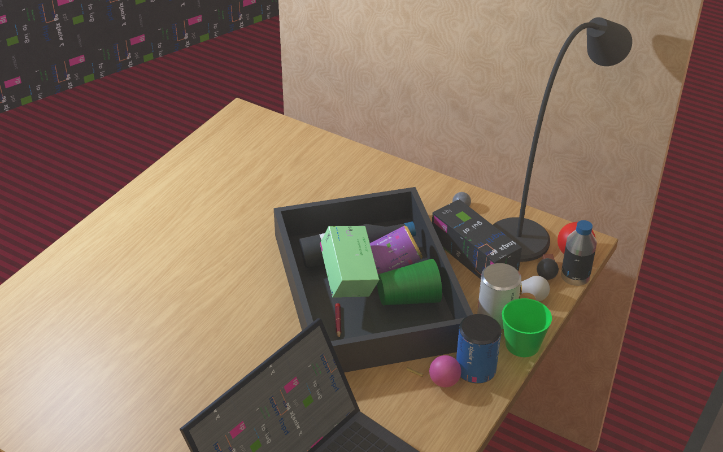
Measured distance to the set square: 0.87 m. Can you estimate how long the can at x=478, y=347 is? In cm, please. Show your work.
Distance from the camera ≈ 192.5 cm
Edge pixels: (474, 382), (481, 314)
Span in pixels = √((481 − 474)² + (382 − 314)²) = 68 px
Focal length ≈ 1080 px
Real span = distance from the camera × span in pixels ÷ focal length = 192.5 × 68 ÷ 1080 = 12.1 cm
